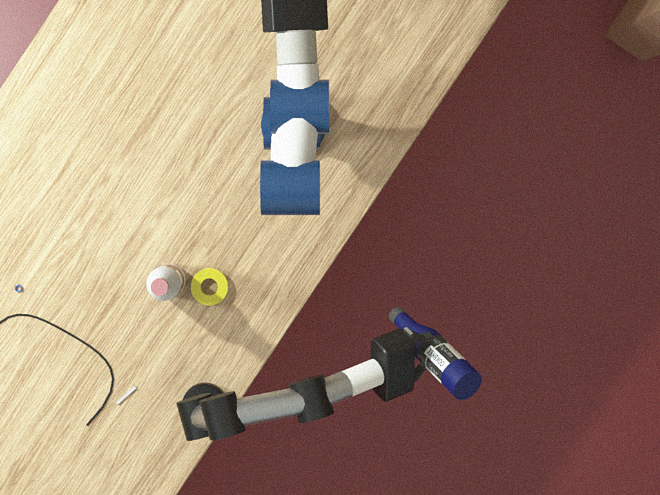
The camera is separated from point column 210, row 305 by 394 cm.
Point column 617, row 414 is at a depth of 461 cm.
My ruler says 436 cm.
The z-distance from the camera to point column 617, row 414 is 436 cm.
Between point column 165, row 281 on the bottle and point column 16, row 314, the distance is 36 cm.
